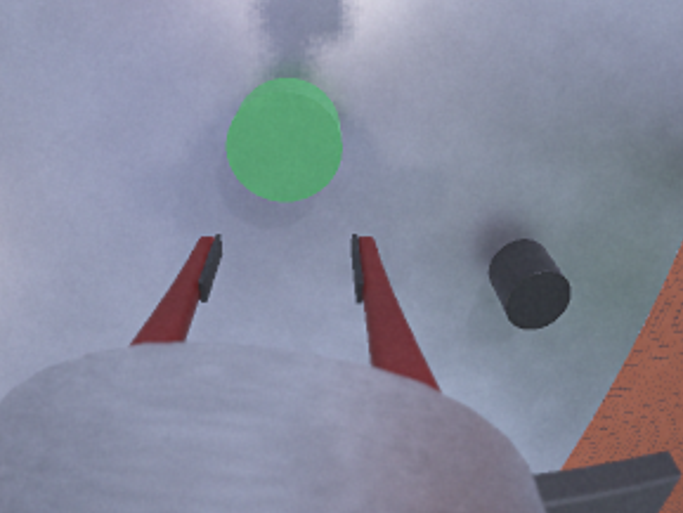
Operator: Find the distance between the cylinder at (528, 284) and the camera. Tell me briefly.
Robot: The cylinder at (528, 284) has a depth from the camera of 29 cm.
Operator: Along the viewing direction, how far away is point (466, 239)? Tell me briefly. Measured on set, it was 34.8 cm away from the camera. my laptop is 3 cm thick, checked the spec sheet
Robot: In camera coordinates, point (466, 239) has a depth of 34.8 cm.
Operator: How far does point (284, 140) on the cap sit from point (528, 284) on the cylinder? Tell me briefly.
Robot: The distance from point (528, 284) on the cylinder to point (284, 140) on the cap is 16.5 cm.
